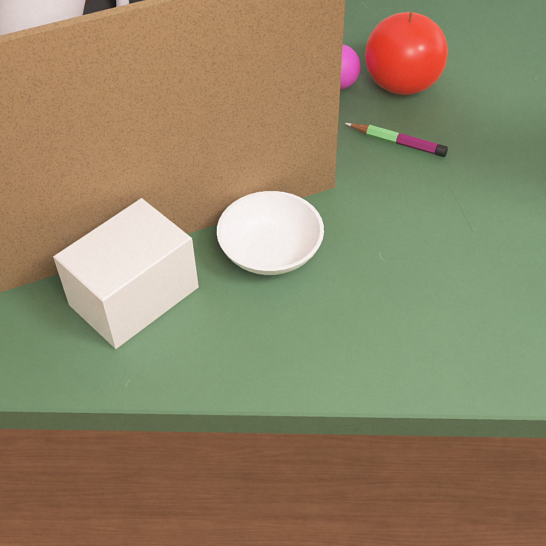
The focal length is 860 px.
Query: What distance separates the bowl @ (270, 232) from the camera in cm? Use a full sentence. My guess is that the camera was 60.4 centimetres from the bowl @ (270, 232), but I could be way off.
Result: The distance from the camera to the bowl @ (270, 232) is 71.7 centimetres.
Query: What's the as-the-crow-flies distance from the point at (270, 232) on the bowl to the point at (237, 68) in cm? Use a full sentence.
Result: In the real scene, the point at (270, 232) on the bowl and the point at (237, 68) are separated by 15.3 centimetres, point to point.
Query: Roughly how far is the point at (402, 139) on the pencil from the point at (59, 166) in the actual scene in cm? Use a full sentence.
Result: A straight line from the point at (402, 139) on the pencil to the point at (59, 166) would be 31.8 centimetres long.
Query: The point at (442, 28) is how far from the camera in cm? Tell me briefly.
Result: The point at (442, 28) sits 89.8 centimetres from the camera.
